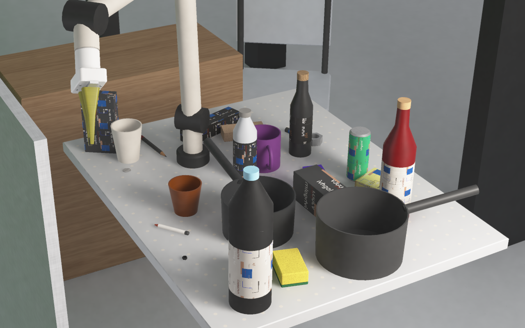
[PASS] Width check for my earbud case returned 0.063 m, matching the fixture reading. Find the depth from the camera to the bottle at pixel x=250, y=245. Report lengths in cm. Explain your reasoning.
Real size ≈ 8.5 cm
Opposite edges: (228, 240), (272, 240)
Size in pixels = 272 - 228 = 44 px
Focal length ≈ 910 px
Depth = focal length · real size / size in pixels = 910 · 8.5 / 44 = 175.8 cm
